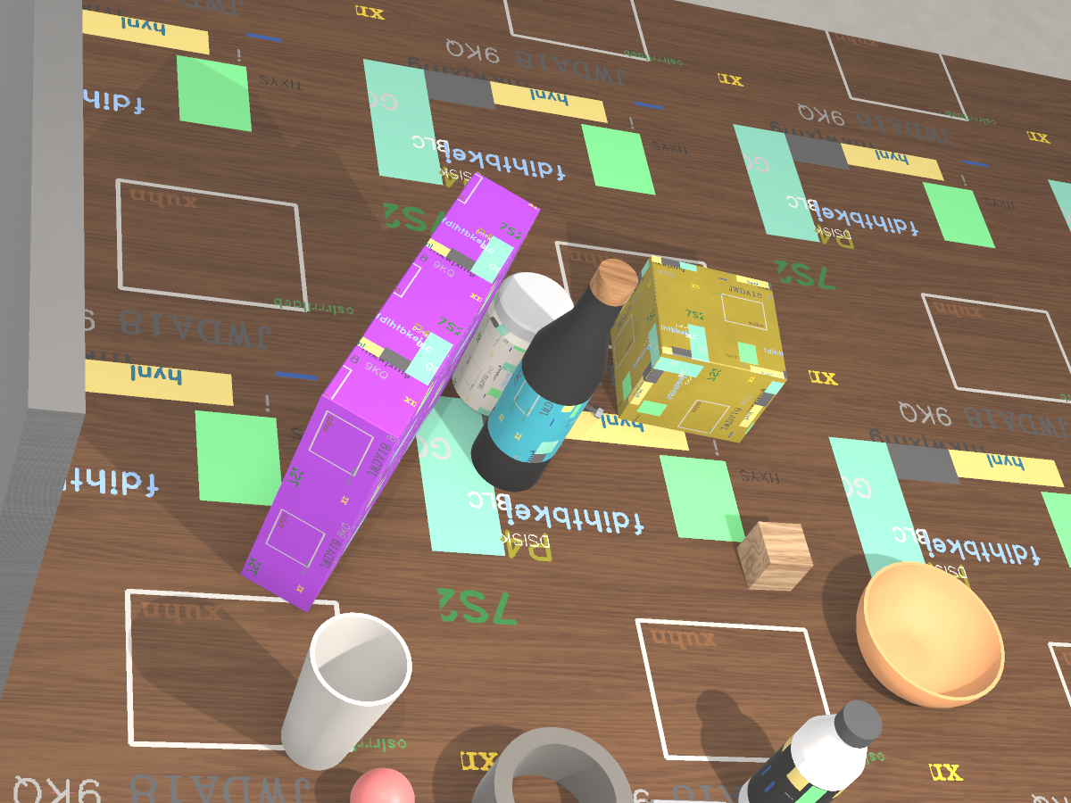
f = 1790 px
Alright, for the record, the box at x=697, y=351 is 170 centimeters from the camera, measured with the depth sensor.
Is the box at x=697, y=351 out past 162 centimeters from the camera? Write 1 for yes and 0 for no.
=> 1
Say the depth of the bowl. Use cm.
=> The depth is 172 centimeters.
